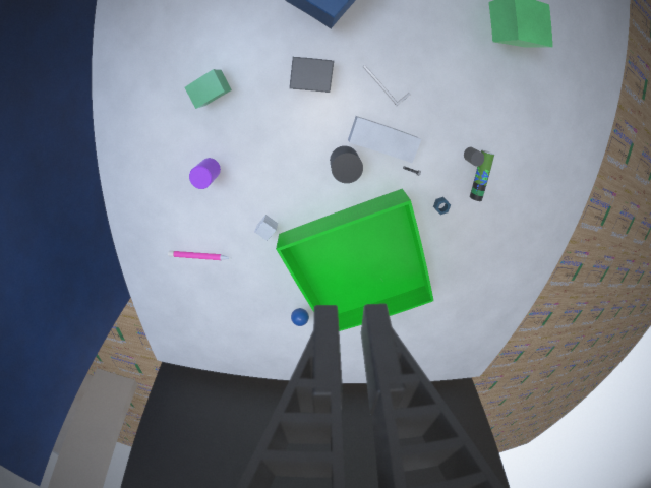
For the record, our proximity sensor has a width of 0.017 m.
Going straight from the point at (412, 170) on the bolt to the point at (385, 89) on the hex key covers 0.101 m.
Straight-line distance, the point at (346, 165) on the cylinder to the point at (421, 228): 0.149 m.
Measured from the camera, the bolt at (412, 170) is 0.329 m away.
